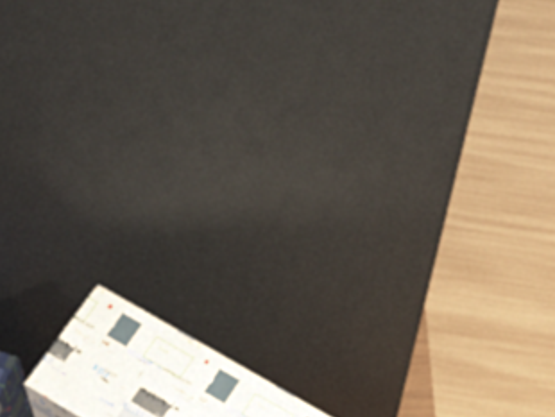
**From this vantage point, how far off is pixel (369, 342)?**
Looks like 778 millimeters.

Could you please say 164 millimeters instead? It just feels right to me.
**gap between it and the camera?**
778 millimeters or so.

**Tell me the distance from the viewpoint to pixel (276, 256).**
About 708 millimeters from the camera.

